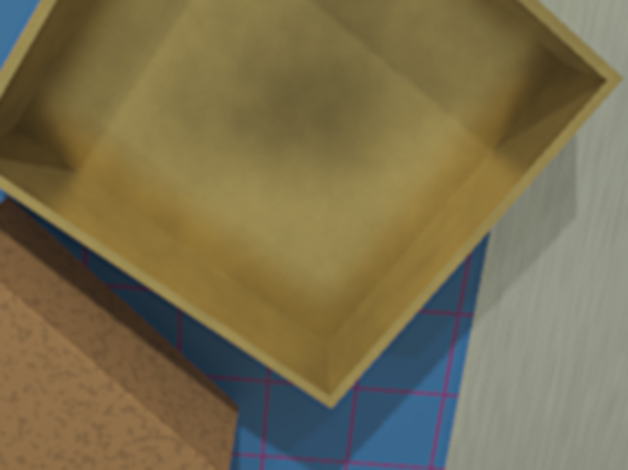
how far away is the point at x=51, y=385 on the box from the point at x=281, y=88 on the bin Estimated: 6 inches.
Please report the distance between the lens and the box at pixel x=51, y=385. Around 13 inches.
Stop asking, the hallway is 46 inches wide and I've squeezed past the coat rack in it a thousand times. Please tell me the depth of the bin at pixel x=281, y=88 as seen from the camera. It's 14 inches away.
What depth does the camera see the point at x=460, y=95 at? Close to 14 inches.
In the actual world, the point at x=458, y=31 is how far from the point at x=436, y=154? Roughly 2 inches in a straight line.
